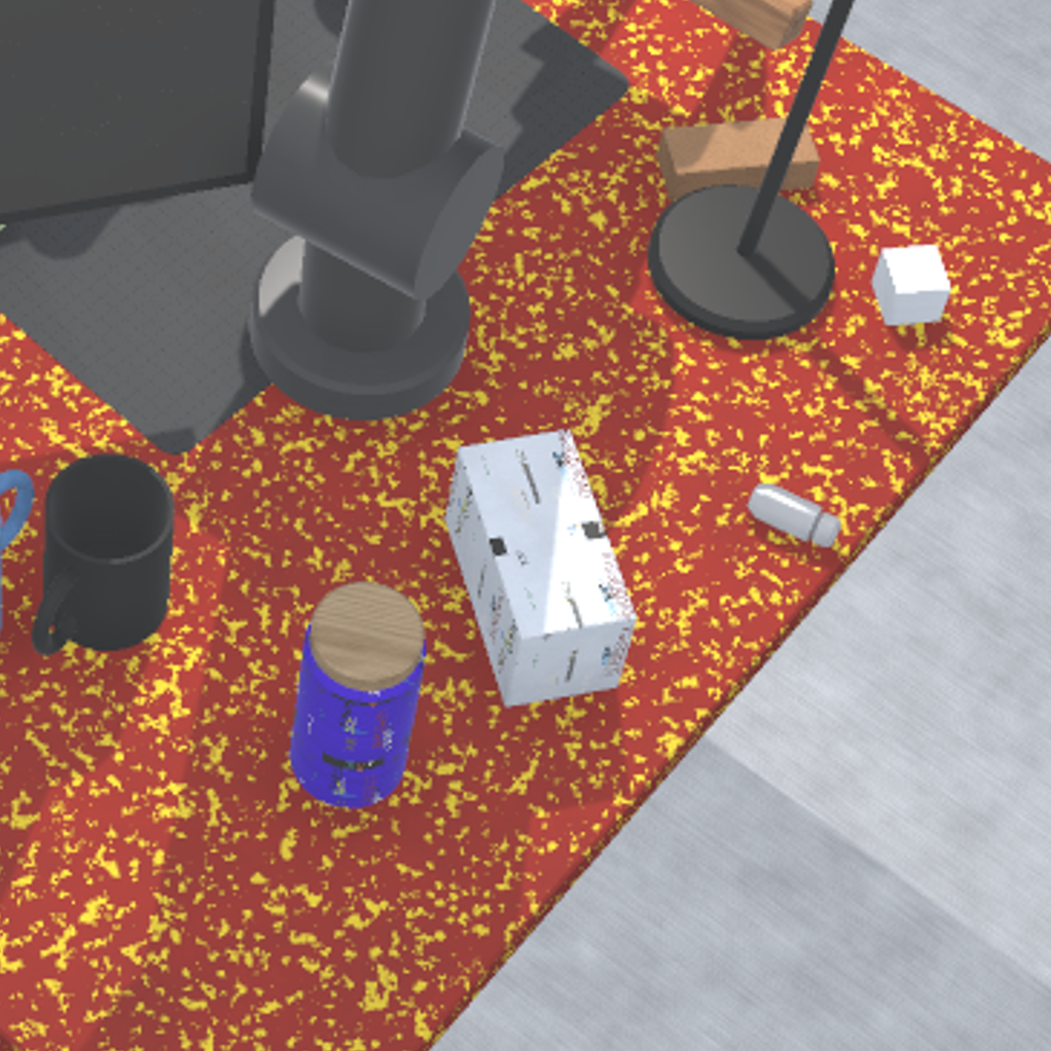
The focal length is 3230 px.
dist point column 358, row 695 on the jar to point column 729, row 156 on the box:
0.52 metres.
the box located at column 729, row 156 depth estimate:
2.03 metres.
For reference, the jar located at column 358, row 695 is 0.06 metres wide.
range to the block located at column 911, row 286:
1.96 metres.
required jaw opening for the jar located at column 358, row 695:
0.06 metres.
